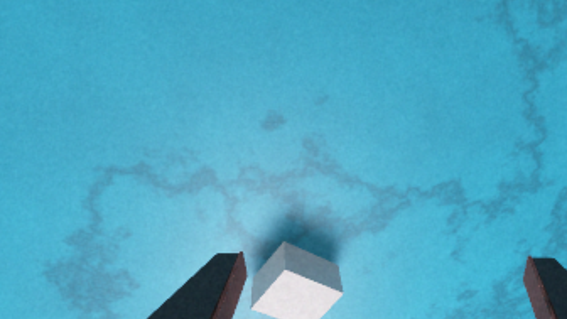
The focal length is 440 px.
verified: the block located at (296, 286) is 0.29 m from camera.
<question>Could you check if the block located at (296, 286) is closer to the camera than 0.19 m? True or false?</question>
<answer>False</answer>
